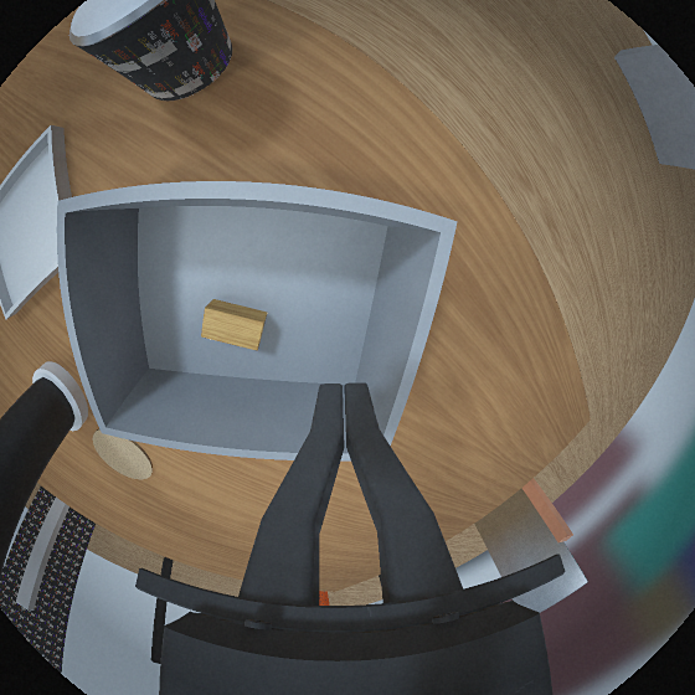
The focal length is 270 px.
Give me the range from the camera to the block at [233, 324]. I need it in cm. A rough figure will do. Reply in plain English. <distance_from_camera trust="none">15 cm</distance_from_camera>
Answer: Its depth is about 18 cm.
